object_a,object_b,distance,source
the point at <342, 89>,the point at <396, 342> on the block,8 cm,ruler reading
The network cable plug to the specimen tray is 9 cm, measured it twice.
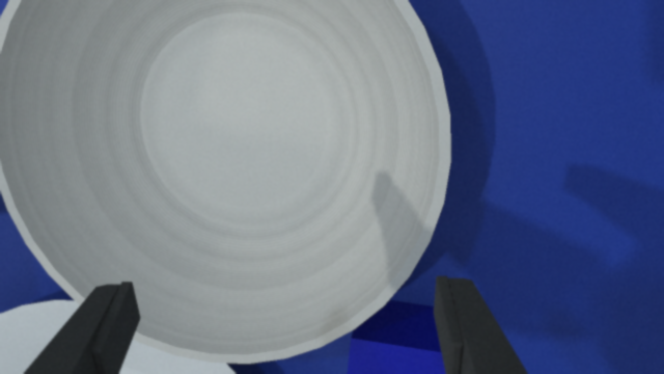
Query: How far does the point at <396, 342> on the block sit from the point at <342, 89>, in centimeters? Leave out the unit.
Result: 8
